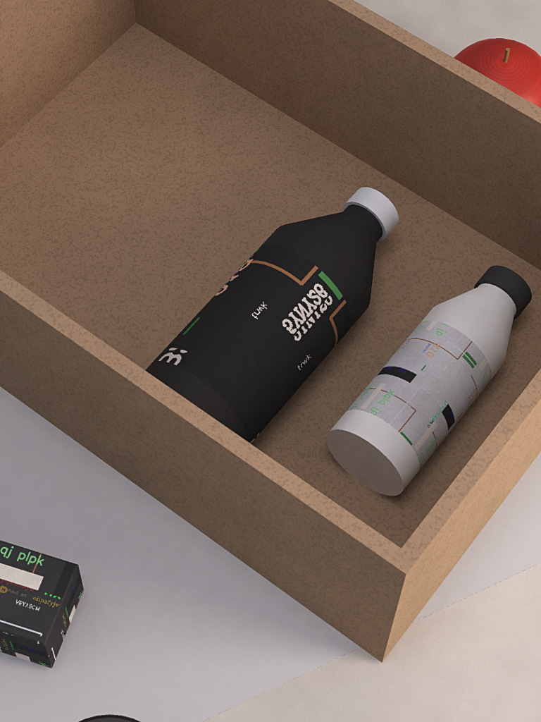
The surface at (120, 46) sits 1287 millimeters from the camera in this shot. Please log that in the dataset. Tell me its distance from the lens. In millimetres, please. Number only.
1287
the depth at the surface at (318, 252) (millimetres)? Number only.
1081
